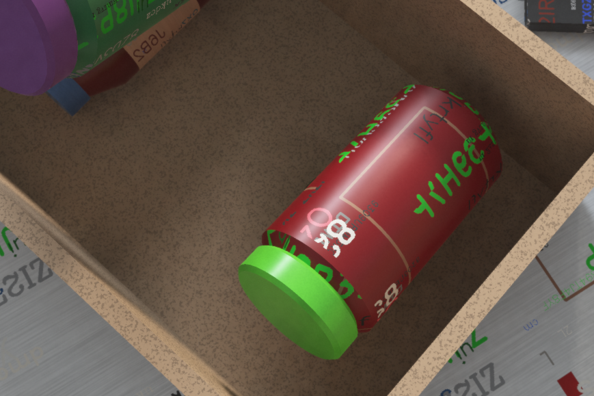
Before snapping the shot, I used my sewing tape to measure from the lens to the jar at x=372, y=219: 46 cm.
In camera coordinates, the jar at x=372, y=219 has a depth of 46 cm.
